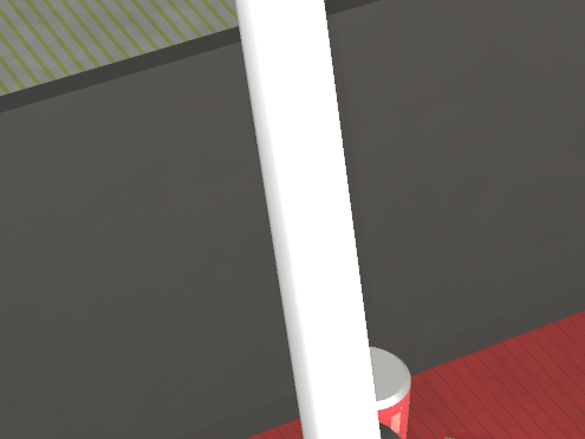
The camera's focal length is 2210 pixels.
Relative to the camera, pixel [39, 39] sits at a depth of 3.5 meters.
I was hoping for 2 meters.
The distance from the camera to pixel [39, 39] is 3.5 meters.
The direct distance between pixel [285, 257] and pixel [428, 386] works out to 0.4 meters.
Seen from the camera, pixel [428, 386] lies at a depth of 1.7 meters.
